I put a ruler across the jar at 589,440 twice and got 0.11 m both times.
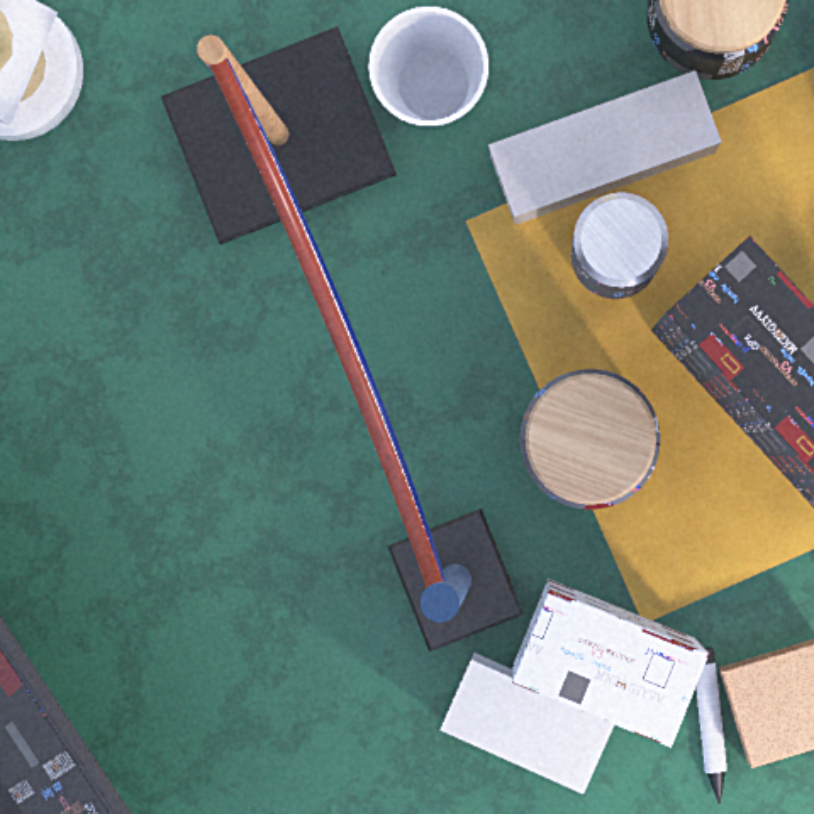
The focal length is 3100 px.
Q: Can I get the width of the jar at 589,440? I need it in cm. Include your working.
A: Real size = 11.0 cm (from the question)
There's nothing to calculate: the width is 11.0 cm.
